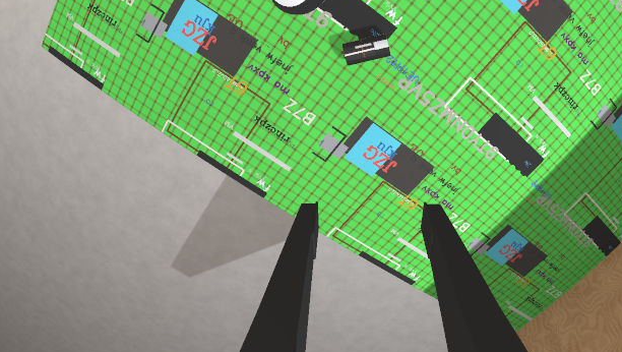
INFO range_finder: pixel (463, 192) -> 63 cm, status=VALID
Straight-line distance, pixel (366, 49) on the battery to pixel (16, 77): 185 cm.
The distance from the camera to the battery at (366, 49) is 50.3 cm.
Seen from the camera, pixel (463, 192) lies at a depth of 63 cm.
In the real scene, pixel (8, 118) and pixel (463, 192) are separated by 211.9 cm, point to point.
